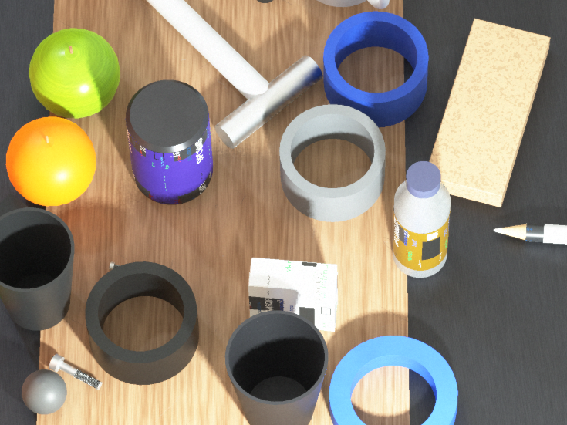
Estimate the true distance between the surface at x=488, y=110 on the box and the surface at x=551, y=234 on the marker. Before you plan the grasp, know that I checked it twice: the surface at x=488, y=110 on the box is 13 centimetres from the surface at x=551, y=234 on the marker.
The straight-line distance between the surface at x=488, y=110 on the box and the surface at x=551, y=234 on the marker is 13 centimetres.
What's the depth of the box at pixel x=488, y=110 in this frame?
Seen from the camera, the box at pixel x=488, y=110 lies at a depth of 279 centimetres.
